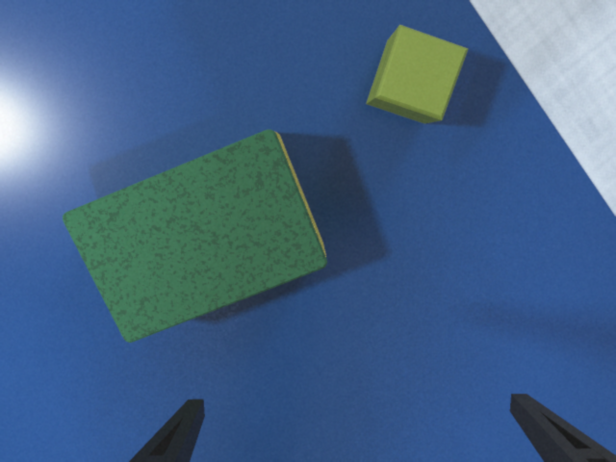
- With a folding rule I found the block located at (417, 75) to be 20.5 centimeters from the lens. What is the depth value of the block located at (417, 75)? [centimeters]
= 20.5
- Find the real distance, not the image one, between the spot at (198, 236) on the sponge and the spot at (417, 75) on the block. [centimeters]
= 12.9
